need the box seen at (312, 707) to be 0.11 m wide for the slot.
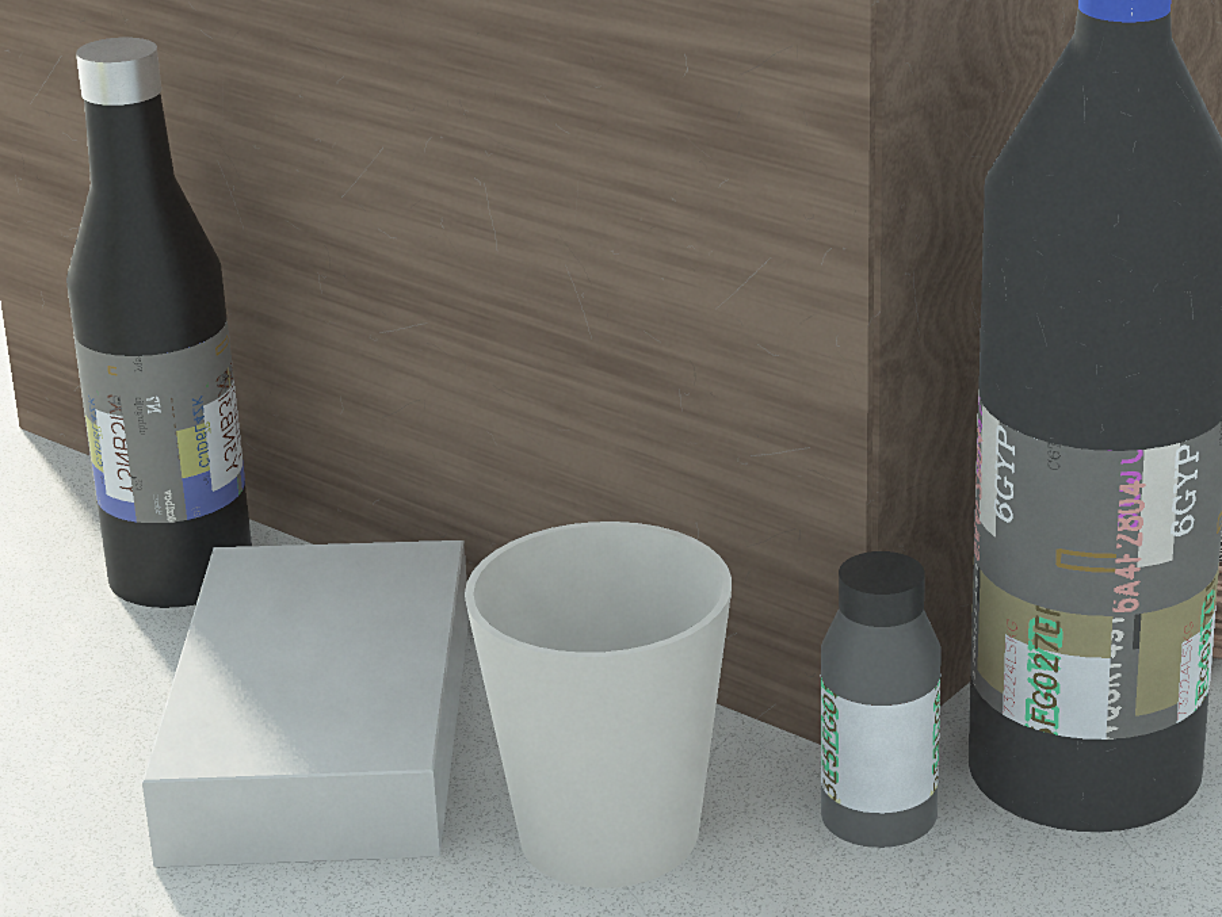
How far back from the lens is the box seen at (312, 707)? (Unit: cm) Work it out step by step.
True size ≈ 10.5 cm
Edges: (166, 708), (458, 699)
Size in pixels = √((458 − 166)² + (708 − 699)²) = 292 px
Focal length ≈ 2620 px
Distance from the camera = focal length × true size ÷ size in pixels = 2620 × 10.5 ÷ 292 = 94.2 cm
